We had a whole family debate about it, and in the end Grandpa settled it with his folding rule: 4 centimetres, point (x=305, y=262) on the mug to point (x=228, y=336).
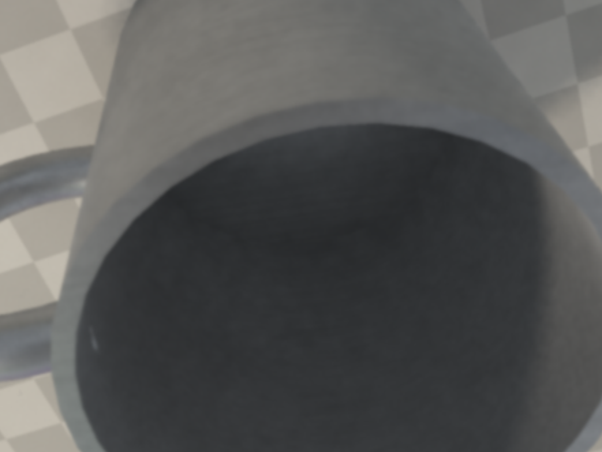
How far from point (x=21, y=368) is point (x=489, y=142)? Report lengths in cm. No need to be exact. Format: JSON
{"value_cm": 8}
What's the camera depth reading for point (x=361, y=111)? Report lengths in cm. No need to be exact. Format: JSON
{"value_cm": 12}
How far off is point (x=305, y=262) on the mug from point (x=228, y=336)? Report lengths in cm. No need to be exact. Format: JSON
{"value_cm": 4}
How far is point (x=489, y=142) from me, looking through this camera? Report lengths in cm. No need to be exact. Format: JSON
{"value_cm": 12}
